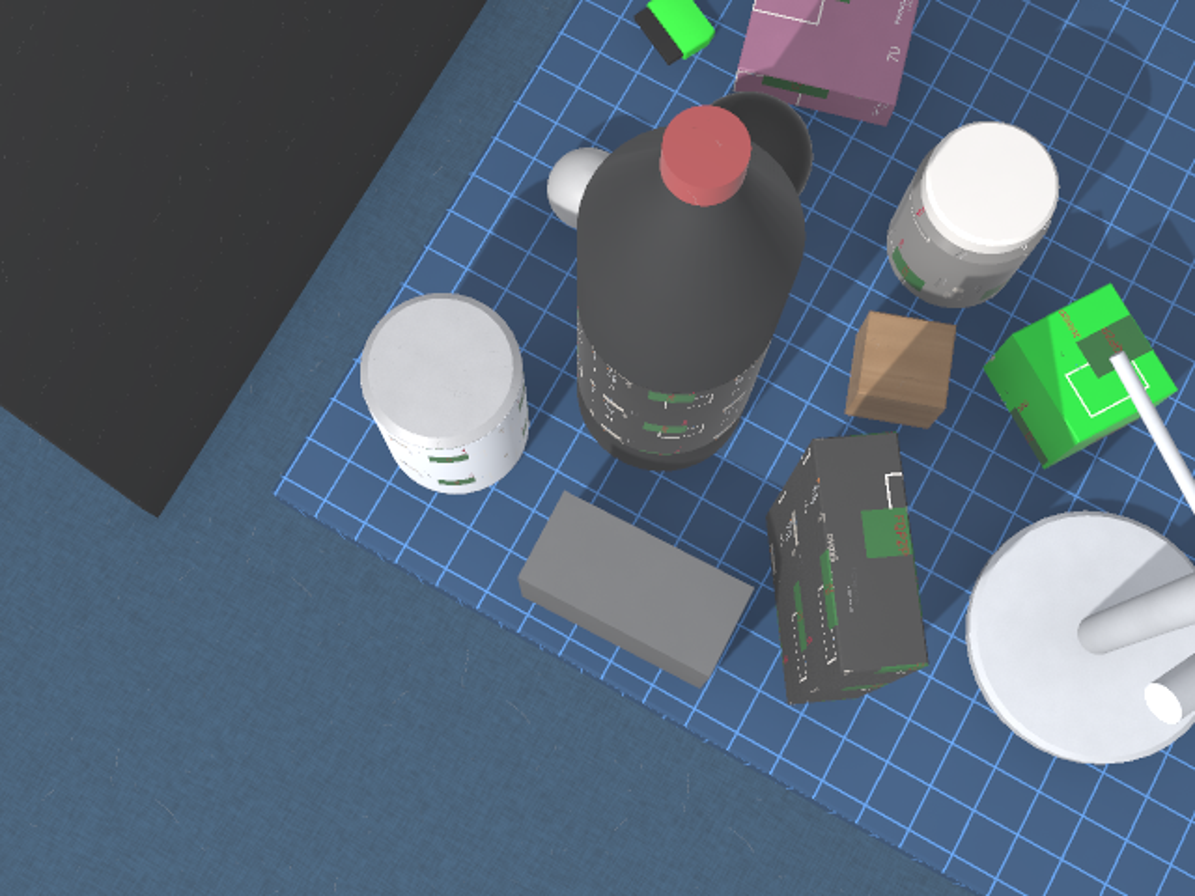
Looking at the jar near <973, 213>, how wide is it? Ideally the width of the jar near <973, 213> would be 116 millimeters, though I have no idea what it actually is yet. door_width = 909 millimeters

About 68 millimeters

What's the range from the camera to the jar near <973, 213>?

About 772 millimeters

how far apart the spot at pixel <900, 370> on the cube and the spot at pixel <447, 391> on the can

About 231 millimeters

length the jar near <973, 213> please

About 104 millimeters

